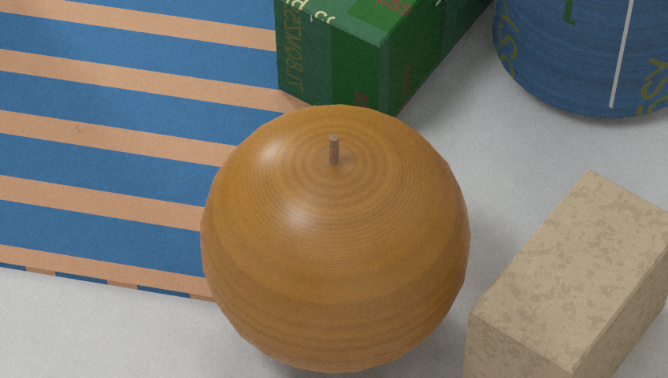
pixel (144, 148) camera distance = 52.1 cm
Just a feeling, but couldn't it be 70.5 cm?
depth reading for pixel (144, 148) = 52.1 cm
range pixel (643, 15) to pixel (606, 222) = 7.2 cm
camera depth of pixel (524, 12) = 50.7 cm
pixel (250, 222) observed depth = 42.6 cm
